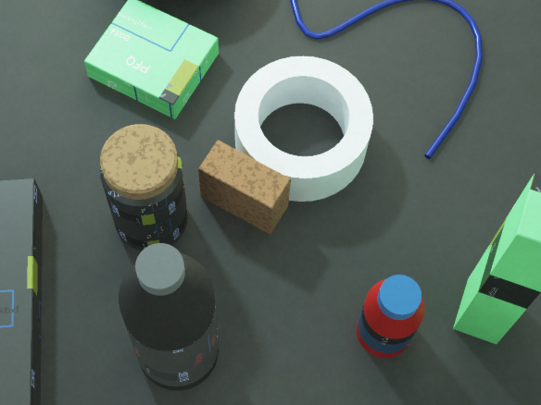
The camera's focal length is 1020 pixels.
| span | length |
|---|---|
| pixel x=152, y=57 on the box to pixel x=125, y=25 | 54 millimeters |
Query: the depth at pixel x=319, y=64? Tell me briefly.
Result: The range from the camera to pixel x=319, y=64 is 1110 millimeters.
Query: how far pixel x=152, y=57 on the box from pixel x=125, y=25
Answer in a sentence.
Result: Measured point to point, pixel x=152, y=57 on the box and pixel x=125, y=25 are 54 millimeters apart.
